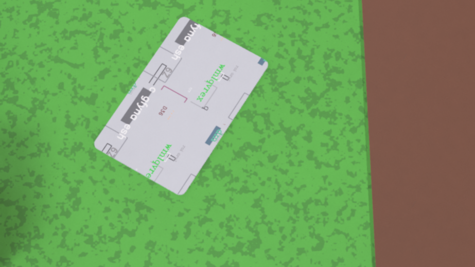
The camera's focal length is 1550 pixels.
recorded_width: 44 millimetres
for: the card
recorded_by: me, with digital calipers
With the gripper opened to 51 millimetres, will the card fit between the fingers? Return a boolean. true
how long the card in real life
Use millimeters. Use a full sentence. Along its longest axis, the card measures 70 millimetres.
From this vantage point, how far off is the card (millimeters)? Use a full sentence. The distance between the lens and the card is 651 millimetres.
